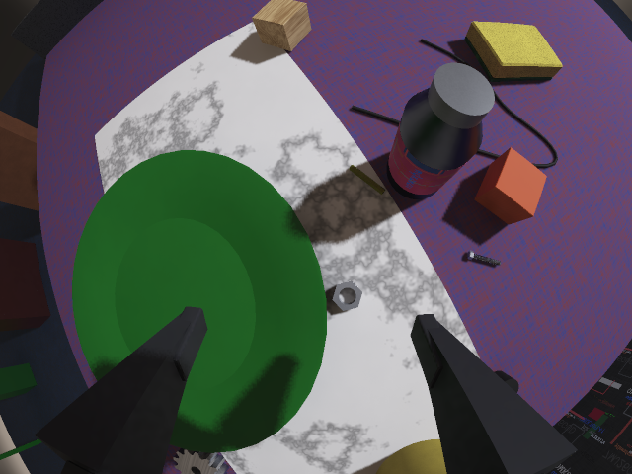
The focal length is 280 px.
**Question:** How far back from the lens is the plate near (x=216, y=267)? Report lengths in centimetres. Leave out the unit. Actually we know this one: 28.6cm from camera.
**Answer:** 28.6

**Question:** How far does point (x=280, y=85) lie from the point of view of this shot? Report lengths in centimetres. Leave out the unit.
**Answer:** 31

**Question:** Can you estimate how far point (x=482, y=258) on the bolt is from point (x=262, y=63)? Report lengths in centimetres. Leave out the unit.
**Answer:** 35.2

